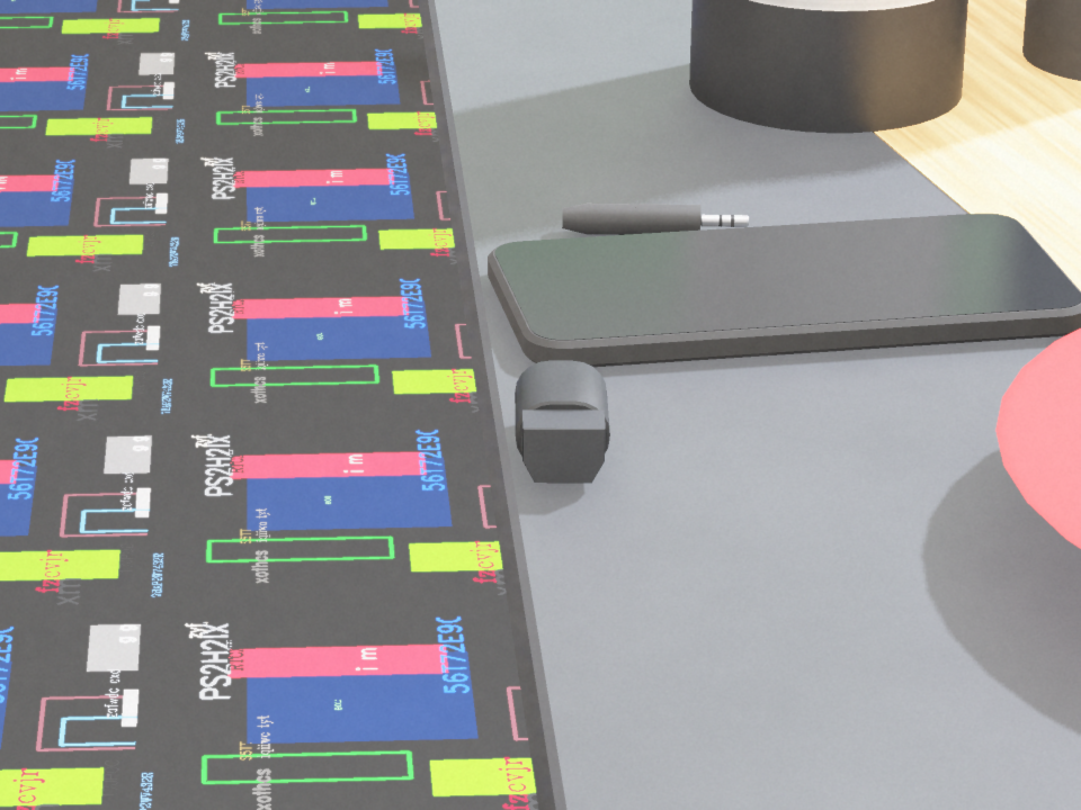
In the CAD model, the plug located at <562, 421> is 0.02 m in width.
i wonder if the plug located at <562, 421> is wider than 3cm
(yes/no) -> No.
